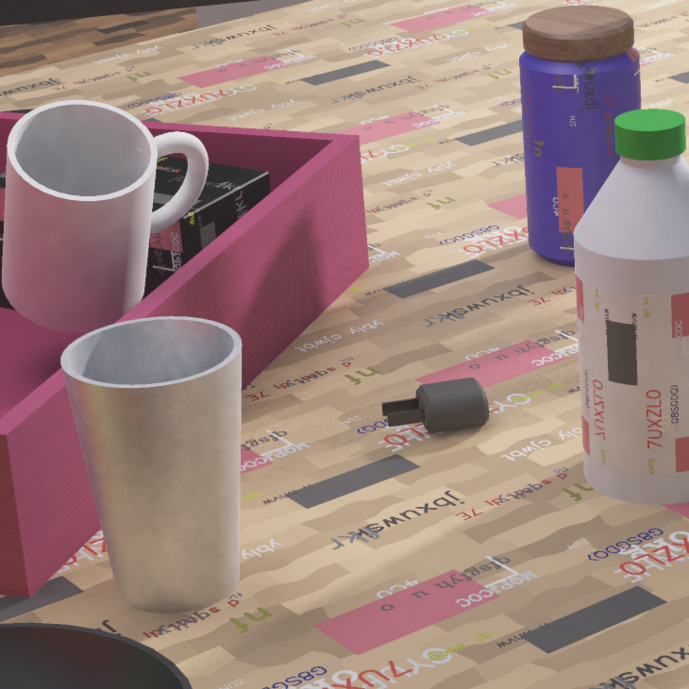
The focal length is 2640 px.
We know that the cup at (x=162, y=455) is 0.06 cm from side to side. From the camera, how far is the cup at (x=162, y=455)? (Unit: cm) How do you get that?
0.06 cm can't be right, so I'll go by the picture.
True span ≈ 6.1 cm
Edge pixels: (86, 464), (240, 464)
Apparent span = 240 - 86 = 154 px
Depth = focal length × true span / apparent span = 2640 × 6.1 / 154 = 104.6 cm
